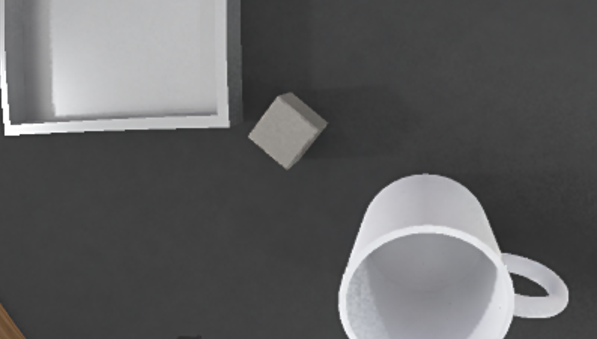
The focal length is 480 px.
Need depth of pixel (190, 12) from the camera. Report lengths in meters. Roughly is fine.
0.27 meters.
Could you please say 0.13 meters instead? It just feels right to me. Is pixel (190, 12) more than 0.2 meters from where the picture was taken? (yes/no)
Yes.
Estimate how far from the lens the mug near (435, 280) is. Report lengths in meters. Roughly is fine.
0.27 meters.
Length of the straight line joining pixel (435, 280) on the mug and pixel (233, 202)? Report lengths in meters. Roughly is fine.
0.13 meters.
